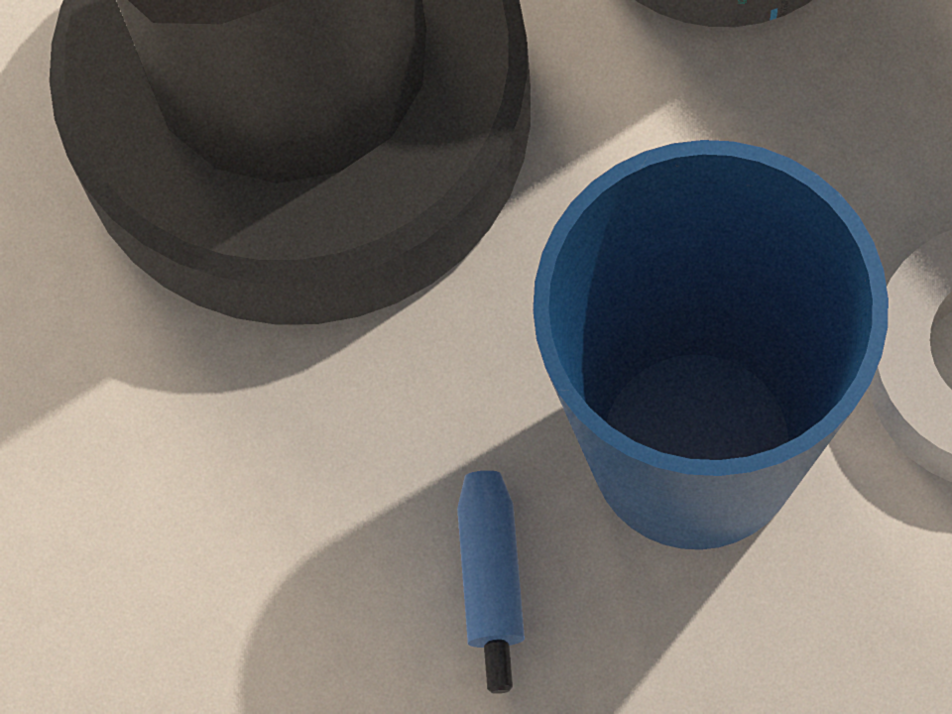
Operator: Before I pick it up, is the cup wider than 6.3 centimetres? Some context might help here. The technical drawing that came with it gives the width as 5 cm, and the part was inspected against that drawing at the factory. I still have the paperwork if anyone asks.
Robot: Nope.
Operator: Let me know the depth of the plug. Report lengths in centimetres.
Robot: 43.1
